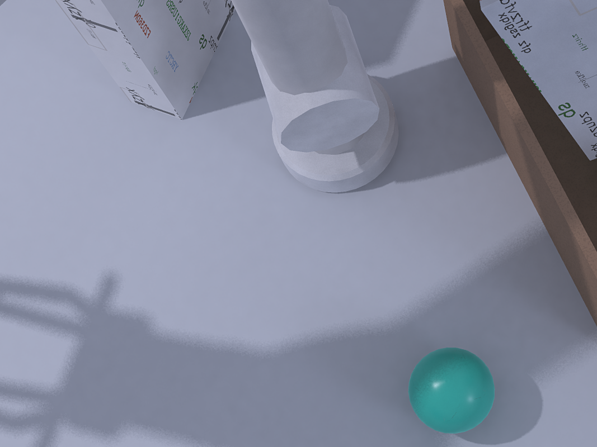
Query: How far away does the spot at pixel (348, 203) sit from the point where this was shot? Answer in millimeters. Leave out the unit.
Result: 1146
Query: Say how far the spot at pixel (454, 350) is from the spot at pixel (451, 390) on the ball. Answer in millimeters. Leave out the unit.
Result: 37
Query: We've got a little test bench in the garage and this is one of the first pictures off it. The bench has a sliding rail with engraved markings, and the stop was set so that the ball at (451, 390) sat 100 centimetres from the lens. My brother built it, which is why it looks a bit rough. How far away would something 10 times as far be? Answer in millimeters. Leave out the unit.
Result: 10000
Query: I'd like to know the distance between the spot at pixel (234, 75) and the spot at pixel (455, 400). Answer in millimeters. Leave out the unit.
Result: 374
